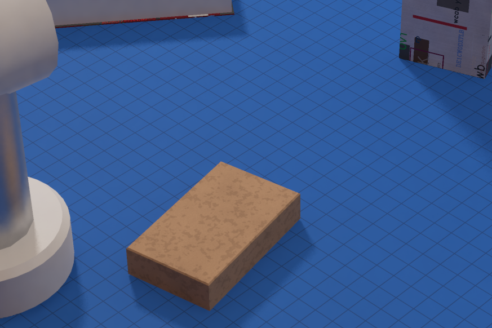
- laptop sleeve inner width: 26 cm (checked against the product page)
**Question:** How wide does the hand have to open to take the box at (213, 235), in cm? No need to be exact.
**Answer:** Maybe 6 cm.

